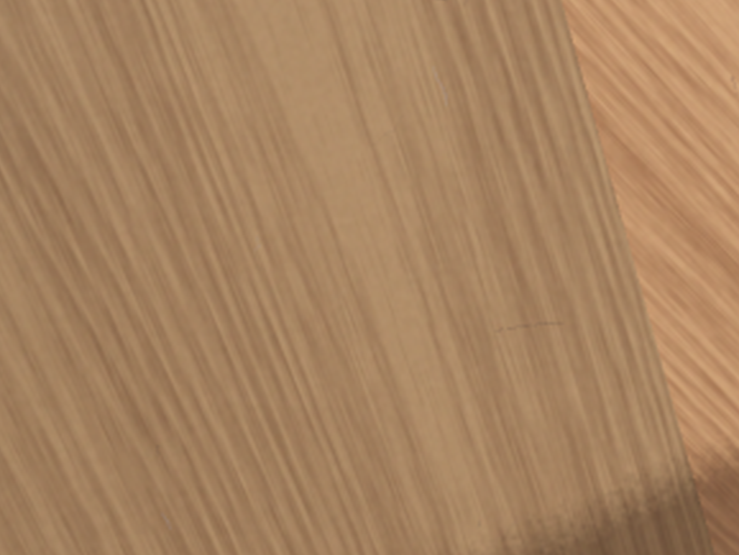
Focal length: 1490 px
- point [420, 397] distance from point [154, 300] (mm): 75
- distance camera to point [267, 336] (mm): 398
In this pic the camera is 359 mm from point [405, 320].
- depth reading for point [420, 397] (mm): 367
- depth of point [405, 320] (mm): 359
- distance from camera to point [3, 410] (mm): 376
